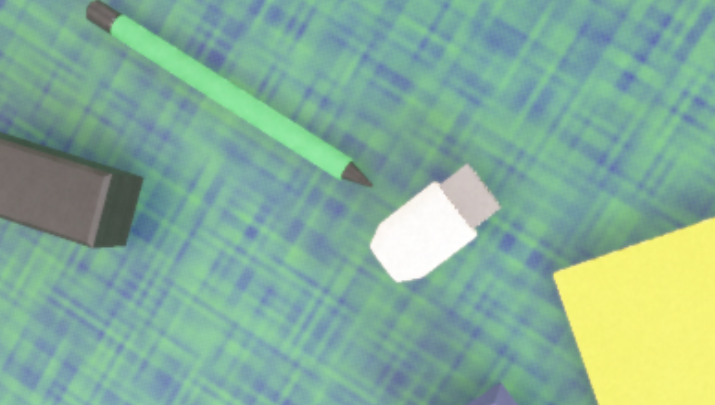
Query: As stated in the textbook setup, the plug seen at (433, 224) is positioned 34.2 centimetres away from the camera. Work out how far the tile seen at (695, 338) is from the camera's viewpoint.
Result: Approximately 33.6 centimetres.
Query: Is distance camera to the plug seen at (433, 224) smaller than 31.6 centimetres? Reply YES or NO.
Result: NO.
